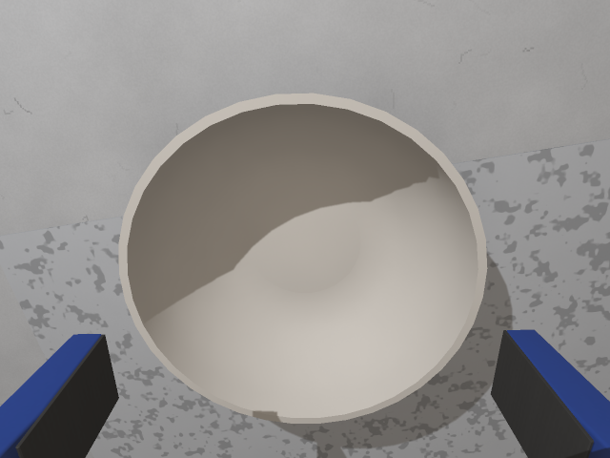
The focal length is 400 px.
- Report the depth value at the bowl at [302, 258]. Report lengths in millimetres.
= 178
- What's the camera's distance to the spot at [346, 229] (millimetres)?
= 173
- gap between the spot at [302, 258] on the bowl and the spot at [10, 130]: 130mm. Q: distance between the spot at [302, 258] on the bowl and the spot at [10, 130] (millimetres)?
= 130
